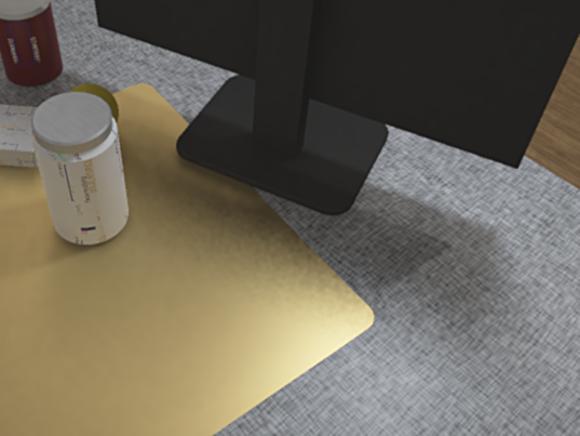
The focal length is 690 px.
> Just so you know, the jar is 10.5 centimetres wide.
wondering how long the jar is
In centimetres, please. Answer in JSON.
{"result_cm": 21.3}
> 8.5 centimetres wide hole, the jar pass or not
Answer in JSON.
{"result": false}
